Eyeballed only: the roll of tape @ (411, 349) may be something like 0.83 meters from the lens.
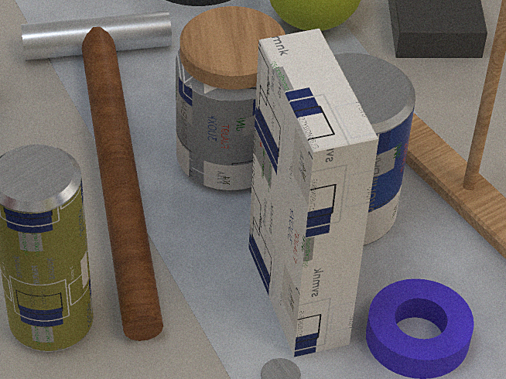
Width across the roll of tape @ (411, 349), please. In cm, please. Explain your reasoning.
Distance ≈ 84.2 cm
Edges: (368, 317), (470, 340)
Apparent size = √((470 - 368)² + (340 - 317)²) = 105 px
Focal length ≈ 1390 px
Real size = distance · apparent size / focal length = 84.2 · 105 / 1390 = 6.4 cm
